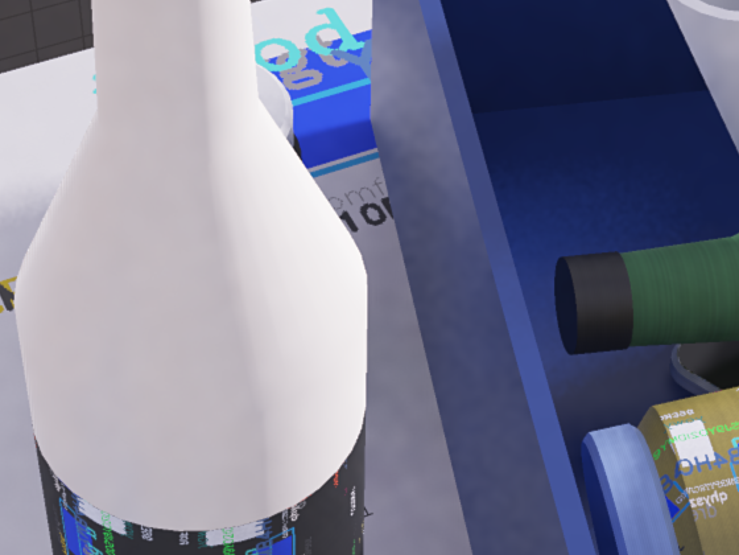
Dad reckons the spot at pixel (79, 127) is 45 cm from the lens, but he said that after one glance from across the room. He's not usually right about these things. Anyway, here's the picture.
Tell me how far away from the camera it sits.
About 78.4 cm from the camera.

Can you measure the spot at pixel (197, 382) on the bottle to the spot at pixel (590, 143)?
approx 35.7 cm

